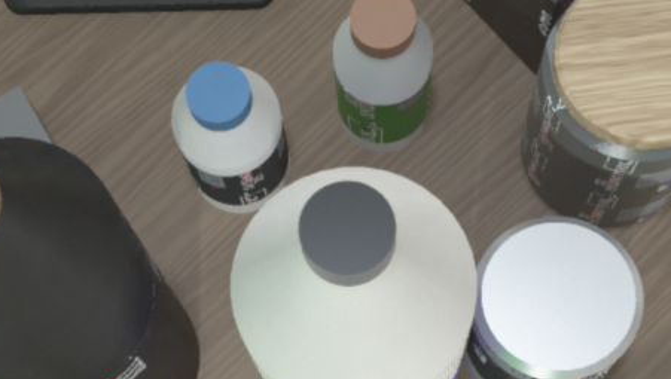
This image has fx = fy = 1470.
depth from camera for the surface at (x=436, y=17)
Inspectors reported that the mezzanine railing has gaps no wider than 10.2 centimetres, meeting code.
80.4 centimetres
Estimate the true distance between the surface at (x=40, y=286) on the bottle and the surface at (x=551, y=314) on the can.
24.3 centimetres
